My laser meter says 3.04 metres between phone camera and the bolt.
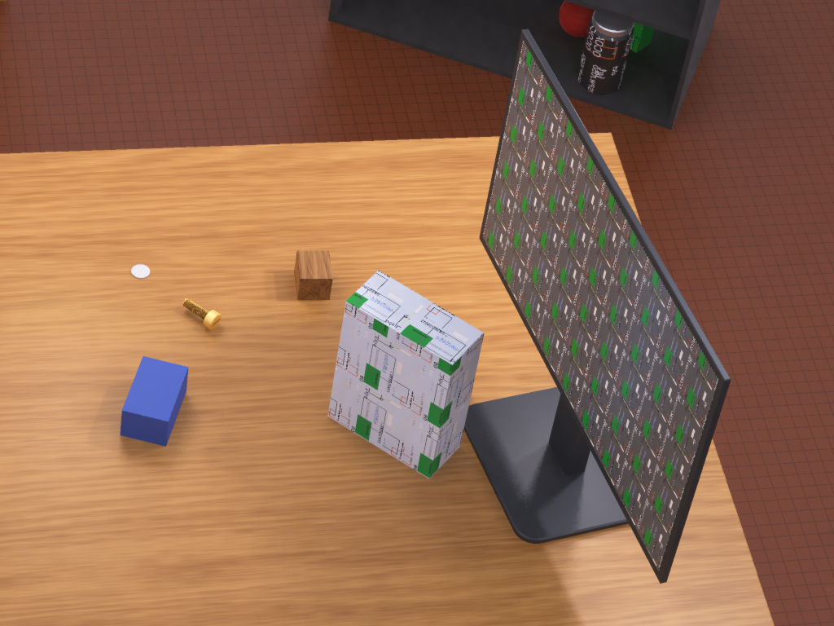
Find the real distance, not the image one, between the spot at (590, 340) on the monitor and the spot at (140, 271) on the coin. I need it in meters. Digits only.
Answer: 0.58
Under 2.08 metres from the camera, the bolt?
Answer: no
